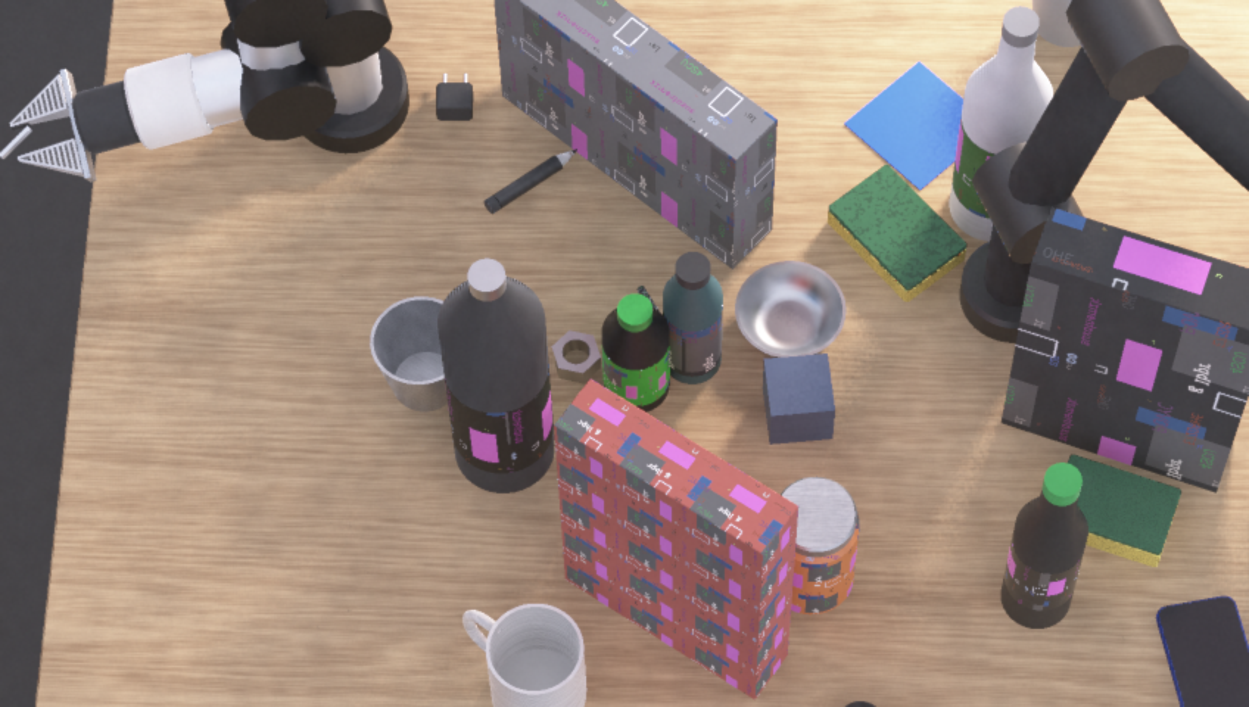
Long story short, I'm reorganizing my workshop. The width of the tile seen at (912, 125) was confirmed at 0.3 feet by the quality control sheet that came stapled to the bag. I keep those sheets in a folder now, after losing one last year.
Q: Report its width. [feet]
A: 0.3 feet.
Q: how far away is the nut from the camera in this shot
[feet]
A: 9.6 feet.
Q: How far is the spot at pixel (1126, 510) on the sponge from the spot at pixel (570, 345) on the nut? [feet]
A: 1.6 feet.
